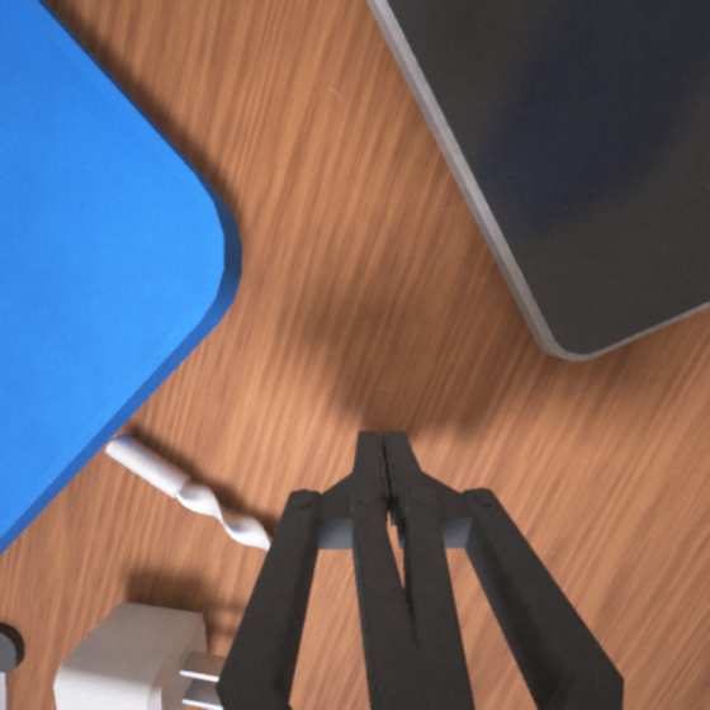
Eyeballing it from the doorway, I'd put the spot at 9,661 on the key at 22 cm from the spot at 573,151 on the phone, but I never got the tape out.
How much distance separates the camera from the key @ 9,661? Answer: 13.3 cm.
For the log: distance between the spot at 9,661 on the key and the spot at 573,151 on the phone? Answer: 31.1 cm.
